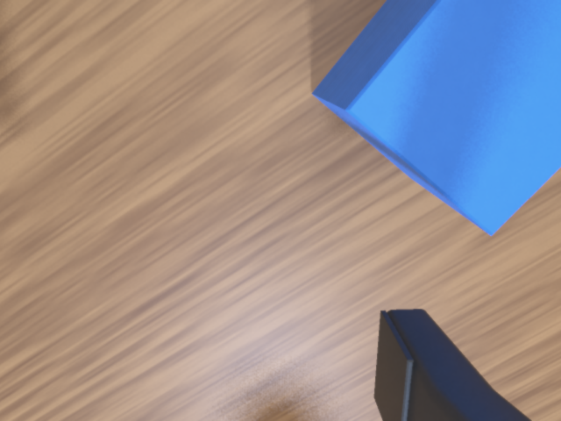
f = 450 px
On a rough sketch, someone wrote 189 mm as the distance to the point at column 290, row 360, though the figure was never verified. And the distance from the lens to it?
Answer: 173 mm
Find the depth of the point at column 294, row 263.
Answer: 160 mm
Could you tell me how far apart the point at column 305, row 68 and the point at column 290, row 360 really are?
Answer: 107 mm
